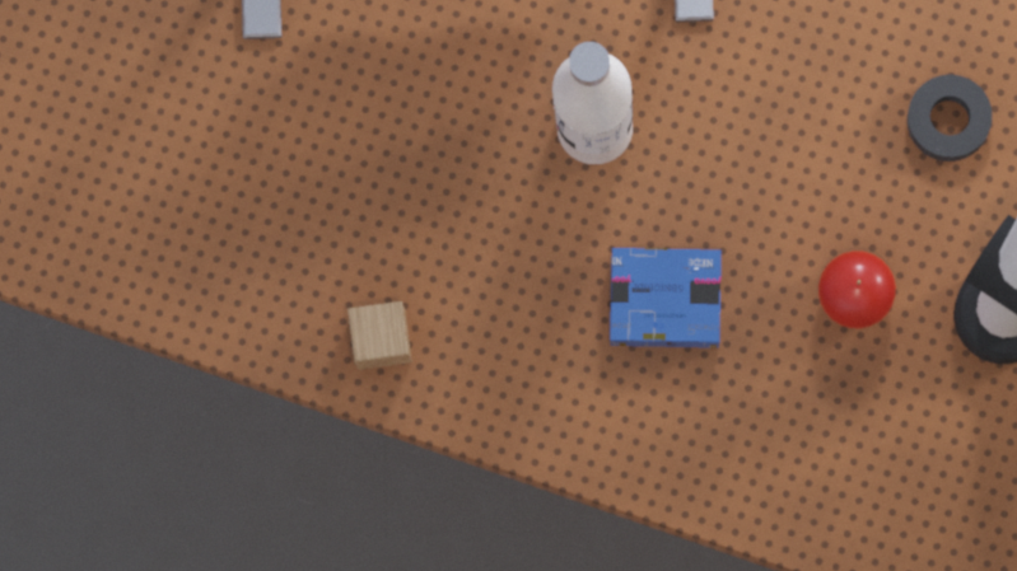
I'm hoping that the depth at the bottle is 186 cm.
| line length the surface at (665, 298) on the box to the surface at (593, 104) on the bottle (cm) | 20 |
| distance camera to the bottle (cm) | 323 |
